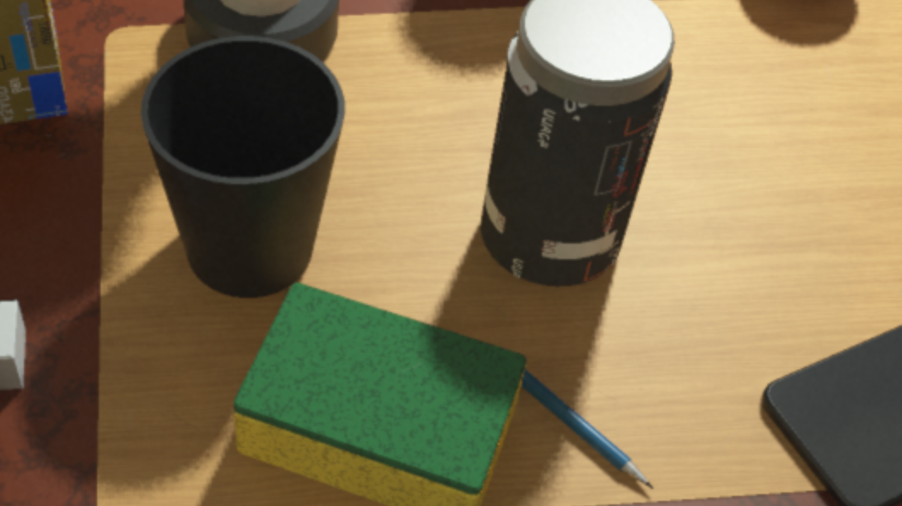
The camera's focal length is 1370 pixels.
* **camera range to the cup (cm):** 67.1
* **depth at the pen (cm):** 61.3
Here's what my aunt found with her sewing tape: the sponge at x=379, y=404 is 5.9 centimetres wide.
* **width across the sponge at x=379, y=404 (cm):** 5.9
